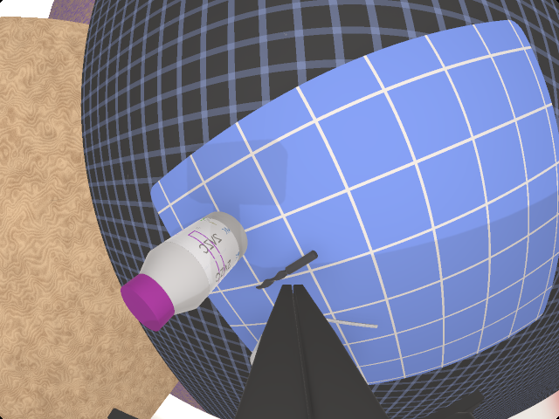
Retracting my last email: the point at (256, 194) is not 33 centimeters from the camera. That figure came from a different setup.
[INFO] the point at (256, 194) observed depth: 15.1 centimeters
